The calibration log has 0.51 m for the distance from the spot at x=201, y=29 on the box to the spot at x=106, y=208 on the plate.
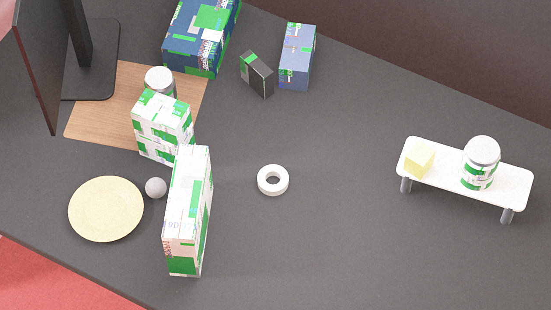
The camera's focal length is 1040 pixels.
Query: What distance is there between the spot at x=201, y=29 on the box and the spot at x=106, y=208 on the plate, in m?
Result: 0.51
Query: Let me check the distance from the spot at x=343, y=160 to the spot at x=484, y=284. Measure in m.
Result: 0.44
